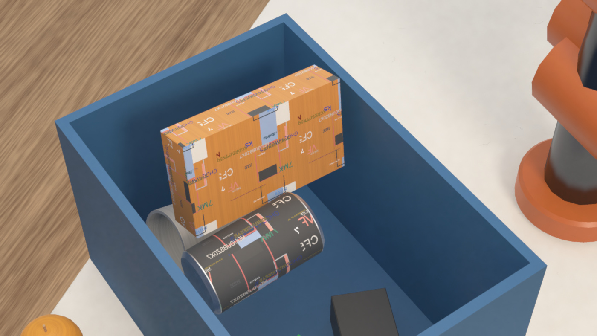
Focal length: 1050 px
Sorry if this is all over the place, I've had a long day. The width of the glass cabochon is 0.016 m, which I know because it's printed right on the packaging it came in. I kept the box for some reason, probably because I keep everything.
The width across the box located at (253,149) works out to 0.1 m.
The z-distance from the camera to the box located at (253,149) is 0.95 m.
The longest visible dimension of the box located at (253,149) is 0.18 m.
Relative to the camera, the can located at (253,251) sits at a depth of 0.95 m.
